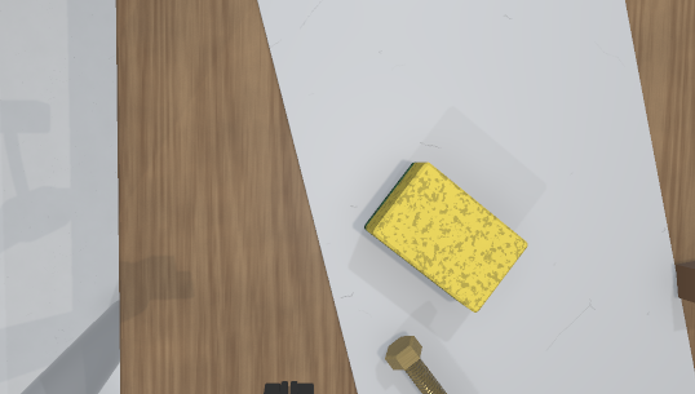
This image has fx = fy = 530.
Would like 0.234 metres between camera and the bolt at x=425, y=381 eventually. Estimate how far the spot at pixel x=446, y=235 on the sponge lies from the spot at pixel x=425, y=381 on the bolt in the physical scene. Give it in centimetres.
around 11.6 cm

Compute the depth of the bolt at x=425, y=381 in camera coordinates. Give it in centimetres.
around 40.6 cm

